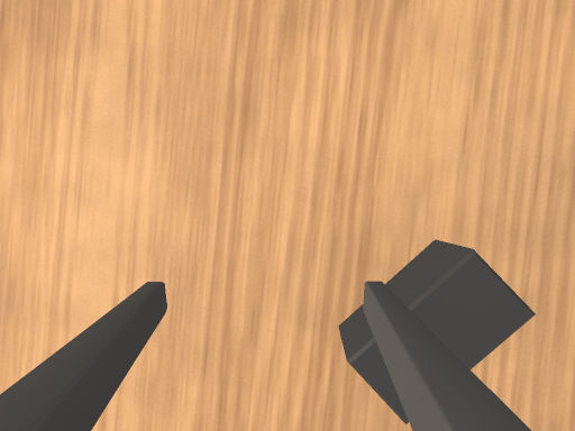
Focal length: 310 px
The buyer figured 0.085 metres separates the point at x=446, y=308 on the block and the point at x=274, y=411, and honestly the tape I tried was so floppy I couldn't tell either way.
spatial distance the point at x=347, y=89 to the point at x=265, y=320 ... 0.113 metres.
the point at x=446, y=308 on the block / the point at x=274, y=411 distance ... 0.095 metres.
